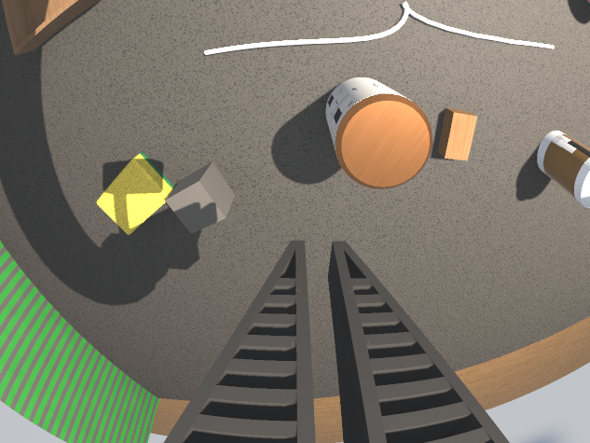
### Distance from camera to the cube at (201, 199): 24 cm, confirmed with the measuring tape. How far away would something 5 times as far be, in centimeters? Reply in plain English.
That would be 120 cm.

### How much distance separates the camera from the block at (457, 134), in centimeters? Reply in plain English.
It's 22.2 cm away.

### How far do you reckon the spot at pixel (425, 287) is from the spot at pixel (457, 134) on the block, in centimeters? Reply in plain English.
It comes to 21.1 cm.

